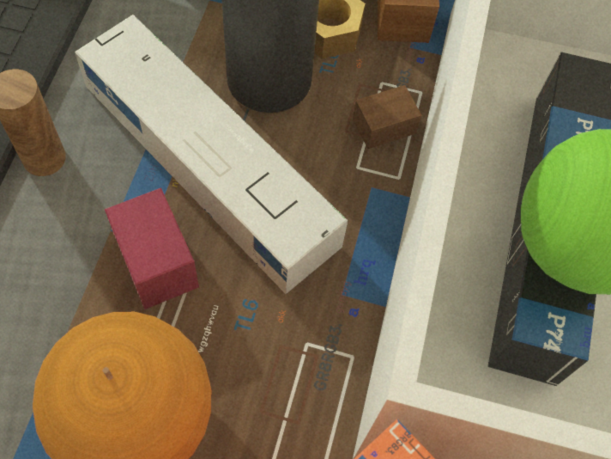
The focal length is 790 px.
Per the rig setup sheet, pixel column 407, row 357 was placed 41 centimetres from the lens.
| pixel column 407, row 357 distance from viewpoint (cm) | 41 |
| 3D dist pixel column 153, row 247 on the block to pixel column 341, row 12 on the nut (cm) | 30 |
